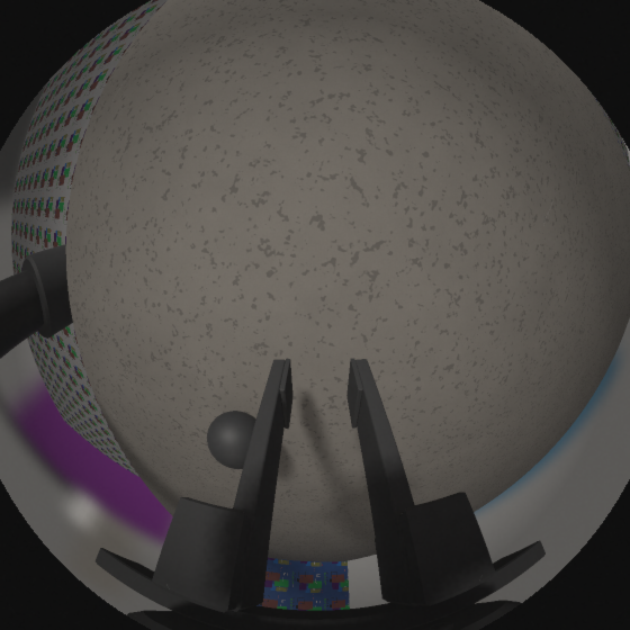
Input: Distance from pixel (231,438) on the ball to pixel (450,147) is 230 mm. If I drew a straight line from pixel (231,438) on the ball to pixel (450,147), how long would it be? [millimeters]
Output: 230 mm.
